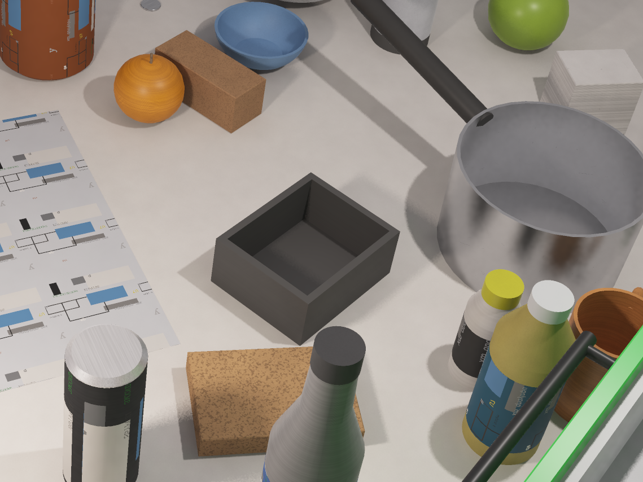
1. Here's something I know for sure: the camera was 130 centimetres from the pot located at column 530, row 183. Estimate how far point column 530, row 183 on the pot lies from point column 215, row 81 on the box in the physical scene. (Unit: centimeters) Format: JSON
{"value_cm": 31.5}
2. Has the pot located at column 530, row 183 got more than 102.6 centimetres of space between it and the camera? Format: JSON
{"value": true}
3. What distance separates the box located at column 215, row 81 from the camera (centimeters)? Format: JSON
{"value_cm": 127.9}
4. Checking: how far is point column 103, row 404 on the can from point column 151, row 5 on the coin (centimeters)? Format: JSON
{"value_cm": 63}
